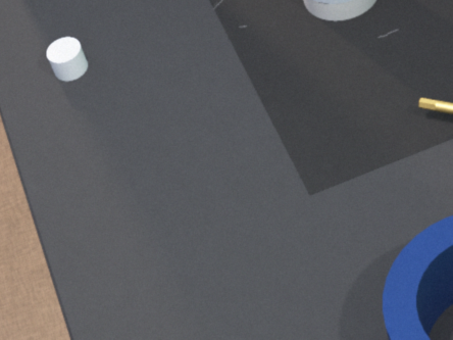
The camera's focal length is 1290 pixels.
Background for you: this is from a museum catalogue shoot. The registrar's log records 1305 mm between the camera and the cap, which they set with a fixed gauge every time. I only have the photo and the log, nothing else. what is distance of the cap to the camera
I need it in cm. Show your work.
Distance from the camera = 130.5 cm (as stated)
No estimate is needed, so the answer is 130.5 cm.
